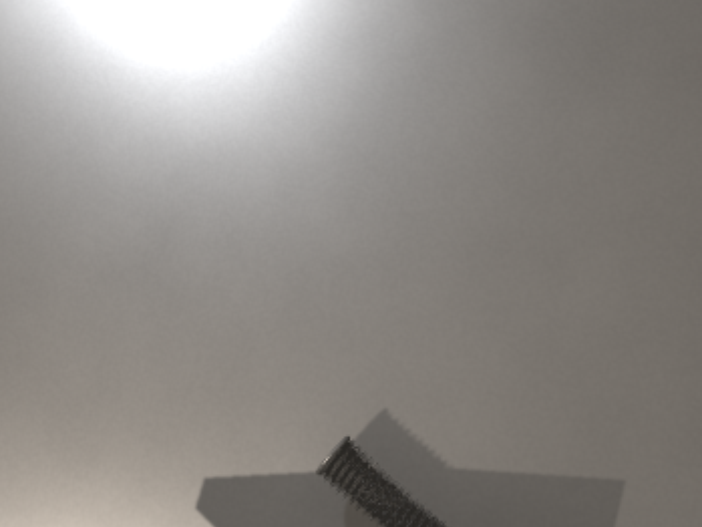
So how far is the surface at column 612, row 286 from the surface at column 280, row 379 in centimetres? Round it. roughly 6 centimetres
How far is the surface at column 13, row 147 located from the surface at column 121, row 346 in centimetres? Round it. roughly 5 centimetres
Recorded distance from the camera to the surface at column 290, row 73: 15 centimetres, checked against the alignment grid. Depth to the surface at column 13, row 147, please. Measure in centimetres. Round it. roughly 15 centimetres
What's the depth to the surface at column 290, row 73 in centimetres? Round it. 15 centimetres
